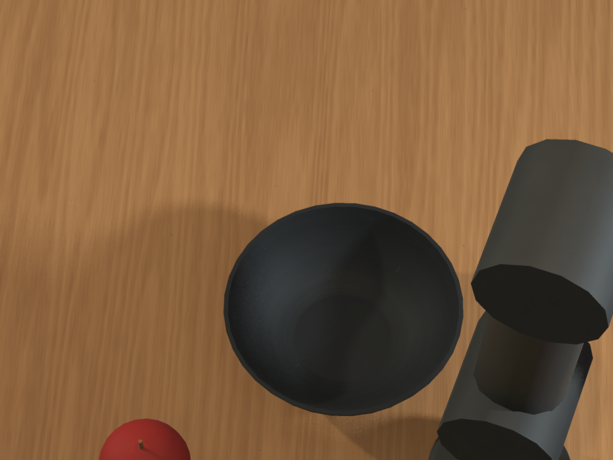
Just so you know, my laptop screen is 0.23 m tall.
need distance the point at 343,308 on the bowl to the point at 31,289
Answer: 0.22 m
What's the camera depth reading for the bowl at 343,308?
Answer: 1.4 m
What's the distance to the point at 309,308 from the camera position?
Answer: 1.4 m
